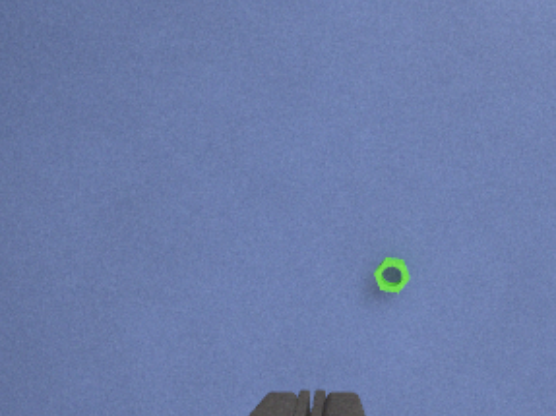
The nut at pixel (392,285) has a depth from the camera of 22 cm.
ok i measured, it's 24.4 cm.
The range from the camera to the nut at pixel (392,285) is 24.4 cm.
